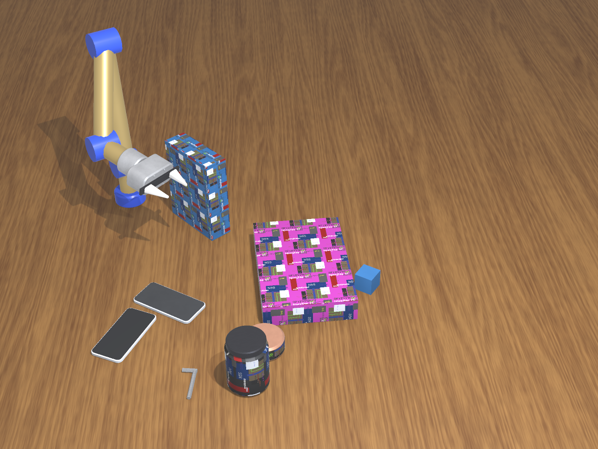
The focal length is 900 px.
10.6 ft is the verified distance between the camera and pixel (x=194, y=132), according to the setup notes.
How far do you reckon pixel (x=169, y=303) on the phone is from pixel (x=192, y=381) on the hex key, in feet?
1
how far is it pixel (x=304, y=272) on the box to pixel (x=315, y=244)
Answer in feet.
0.4
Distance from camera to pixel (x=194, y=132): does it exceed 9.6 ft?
Yes.
